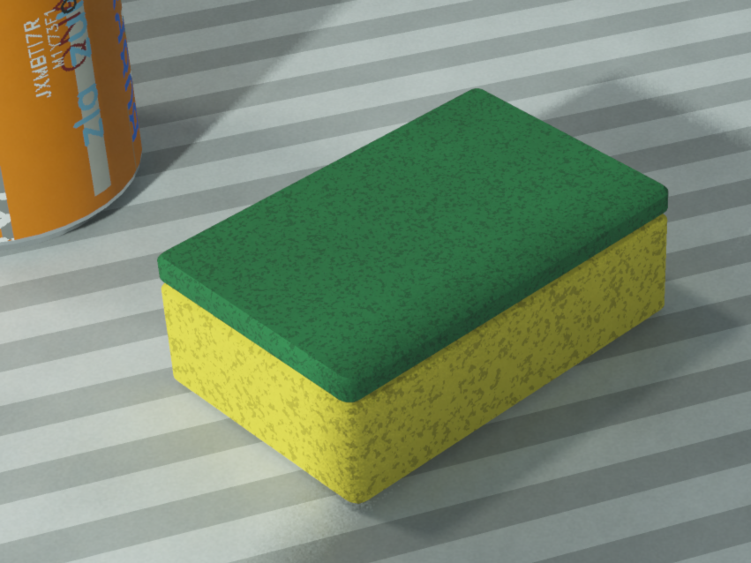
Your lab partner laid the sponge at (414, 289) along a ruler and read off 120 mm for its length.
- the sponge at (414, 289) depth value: 528 mm
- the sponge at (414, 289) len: 120 mm
